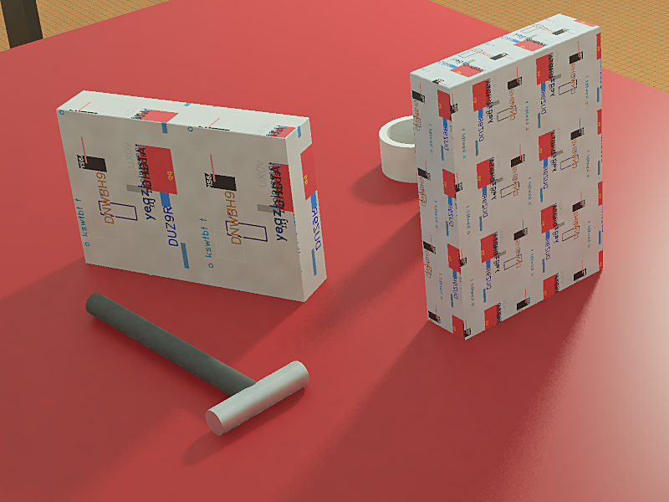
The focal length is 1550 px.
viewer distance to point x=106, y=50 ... 2.39 m
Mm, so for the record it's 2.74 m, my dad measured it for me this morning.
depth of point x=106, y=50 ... 2.74 m
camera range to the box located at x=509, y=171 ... 1.75 m
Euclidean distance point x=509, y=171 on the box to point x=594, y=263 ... 0.22 m
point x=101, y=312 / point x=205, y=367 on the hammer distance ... 0.2 m
